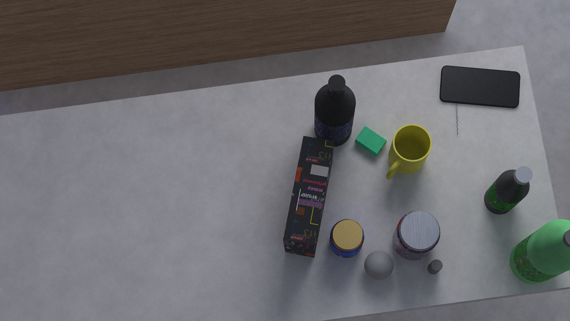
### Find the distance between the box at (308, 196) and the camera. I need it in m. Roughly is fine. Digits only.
1.8

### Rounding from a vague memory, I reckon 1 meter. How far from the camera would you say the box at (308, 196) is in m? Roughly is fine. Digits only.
1.8

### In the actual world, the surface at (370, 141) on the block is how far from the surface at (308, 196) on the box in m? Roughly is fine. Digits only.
0.2

